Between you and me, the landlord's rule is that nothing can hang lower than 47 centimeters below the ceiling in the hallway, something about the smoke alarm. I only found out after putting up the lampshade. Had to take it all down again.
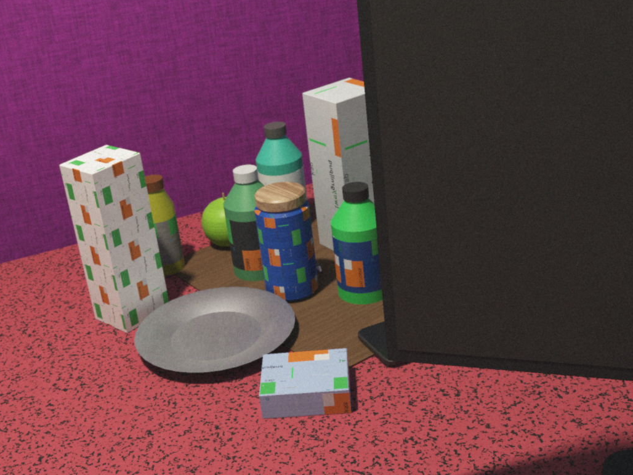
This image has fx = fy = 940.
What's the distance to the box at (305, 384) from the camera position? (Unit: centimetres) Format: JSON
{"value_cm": 92.8}
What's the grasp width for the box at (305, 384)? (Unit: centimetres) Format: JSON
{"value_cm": 8.9}
